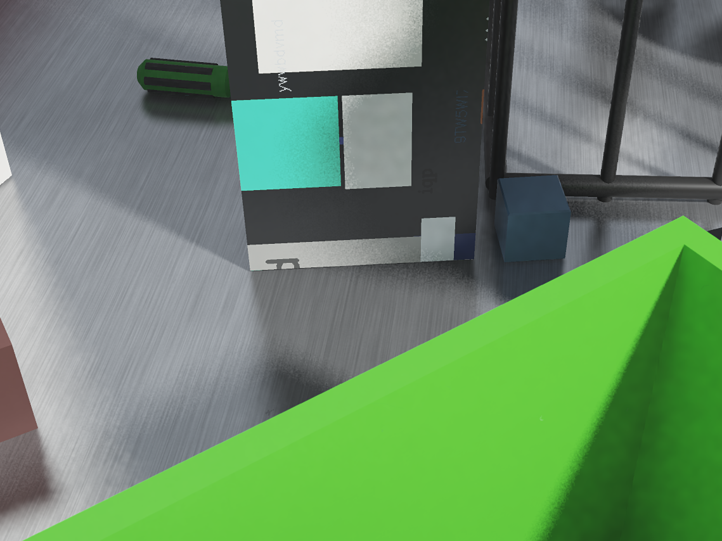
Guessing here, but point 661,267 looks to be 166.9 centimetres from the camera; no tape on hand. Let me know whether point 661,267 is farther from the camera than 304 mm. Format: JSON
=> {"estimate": false}
